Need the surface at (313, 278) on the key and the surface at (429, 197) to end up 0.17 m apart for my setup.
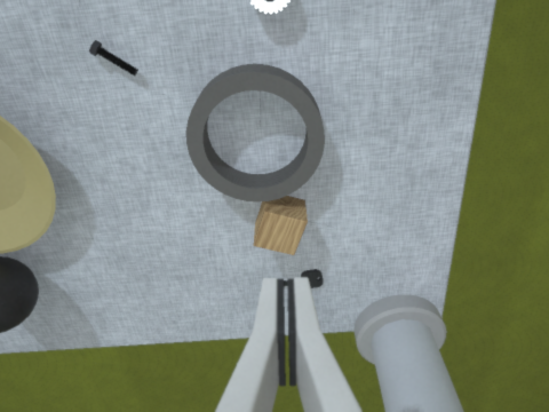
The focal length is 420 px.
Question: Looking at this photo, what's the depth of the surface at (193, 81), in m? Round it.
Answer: roughly 0.3 m

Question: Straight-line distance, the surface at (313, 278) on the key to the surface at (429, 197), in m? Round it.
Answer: roughly 0.13 m

